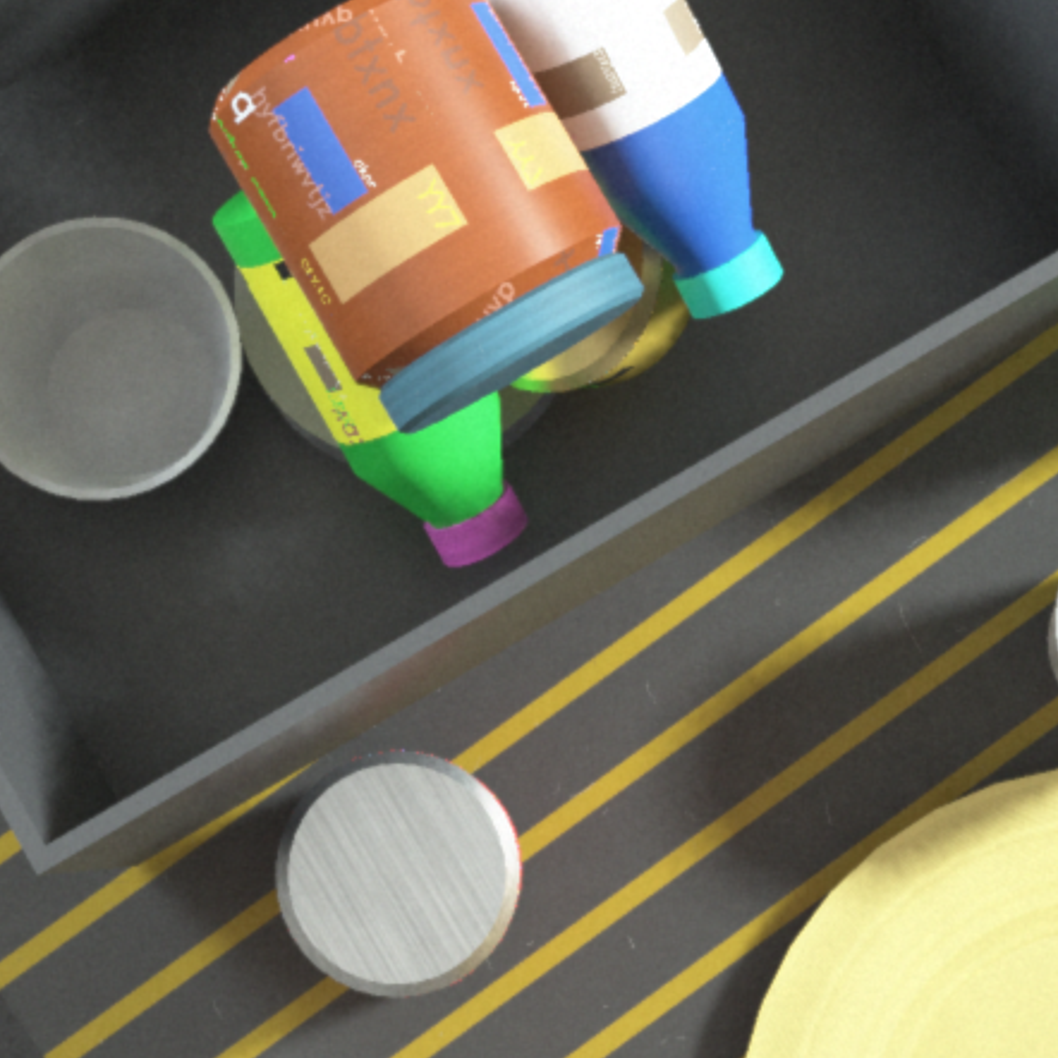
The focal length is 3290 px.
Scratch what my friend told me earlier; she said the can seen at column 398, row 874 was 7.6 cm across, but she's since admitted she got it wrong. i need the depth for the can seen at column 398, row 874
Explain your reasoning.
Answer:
Real size ~ 7.3 cm
Endpoints: (289, 819), (505, 927)
Size in pixels = sqrt((505 - 289)**2 + (927 - 819)**2) = 241 px
Depth = focal length * real size / size in pixels = 3290 * 7.3 / 241 = 99.7 cm
